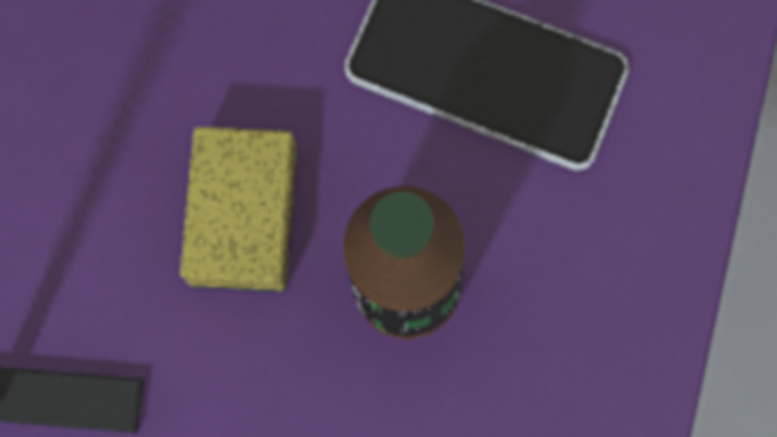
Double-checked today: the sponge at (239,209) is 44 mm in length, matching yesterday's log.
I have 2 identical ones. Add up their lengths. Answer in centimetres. 8.8
